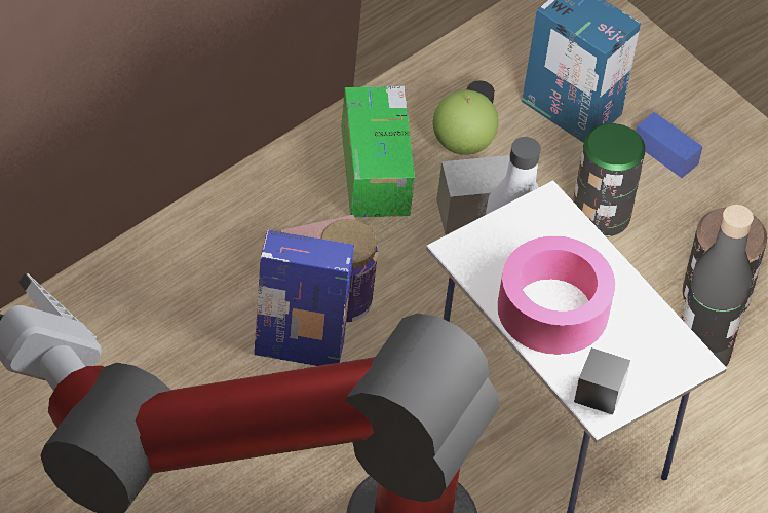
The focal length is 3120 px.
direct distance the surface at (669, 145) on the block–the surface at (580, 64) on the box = 14 centimeters
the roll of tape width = 11 centimeters
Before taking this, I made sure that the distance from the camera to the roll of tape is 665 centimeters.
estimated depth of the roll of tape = 665 centimeters
